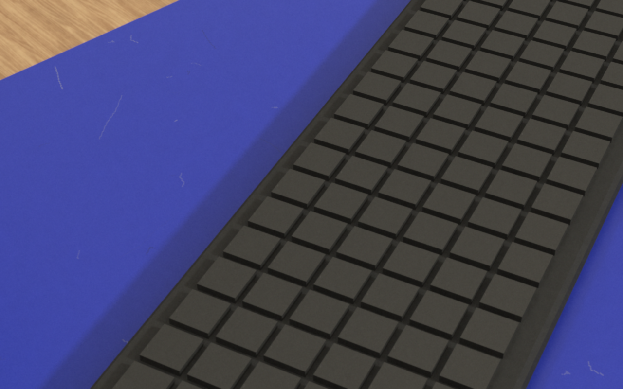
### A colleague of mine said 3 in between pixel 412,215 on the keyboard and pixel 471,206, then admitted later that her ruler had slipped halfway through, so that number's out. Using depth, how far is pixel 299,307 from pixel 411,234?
about 2 in

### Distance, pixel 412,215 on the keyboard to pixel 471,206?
about 1 in

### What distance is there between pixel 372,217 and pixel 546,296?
about 3 in

